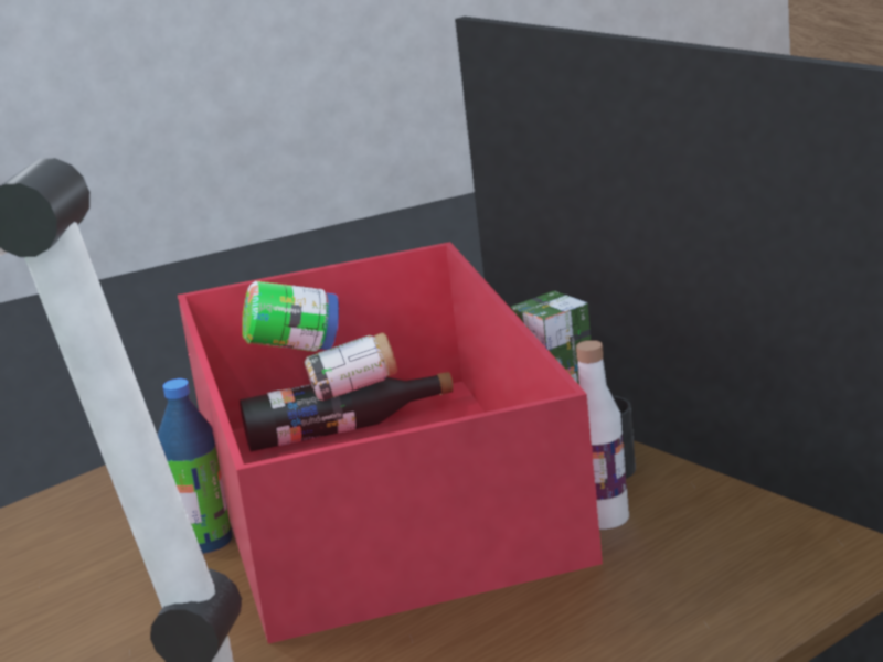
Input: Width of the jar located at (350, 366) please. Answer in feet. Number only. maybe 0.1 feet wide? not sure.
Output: 0.2
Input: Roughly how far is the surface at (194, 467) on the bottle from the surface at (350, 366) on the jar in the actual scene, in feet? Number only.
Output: 1
